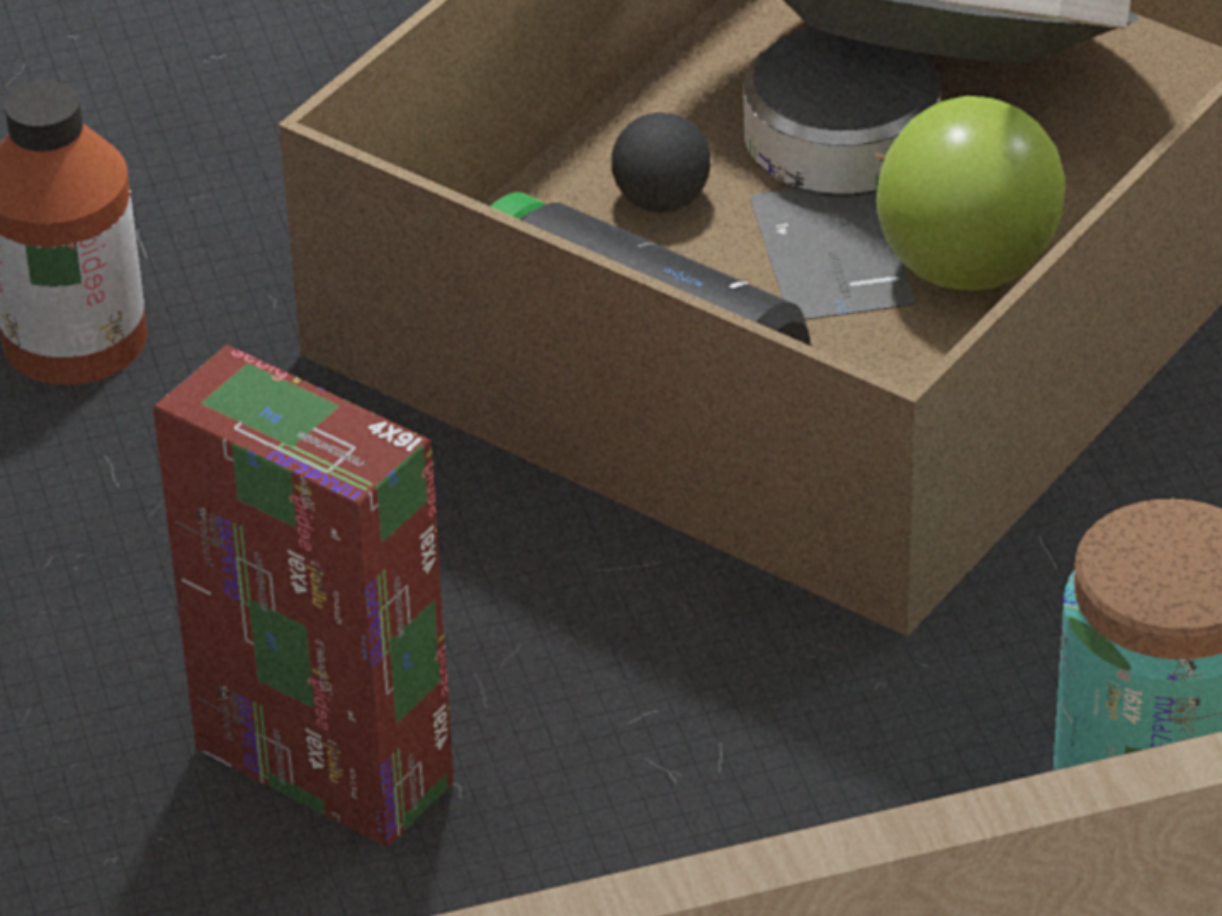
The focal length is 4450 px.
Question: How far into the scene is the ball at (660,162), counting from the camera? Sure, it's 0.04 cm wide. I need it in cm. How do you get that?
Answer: 0.04 cm can't be right, so I'll go by the picture.
Actual size ≈ 4.2 cm
Edges: (611, 162), (709, 162)
Apparent size = 709 - 611 = 98 px
Depth = focal length * actual size / apparent size = 4450 * 4.2 / 98 = 190.7 cm
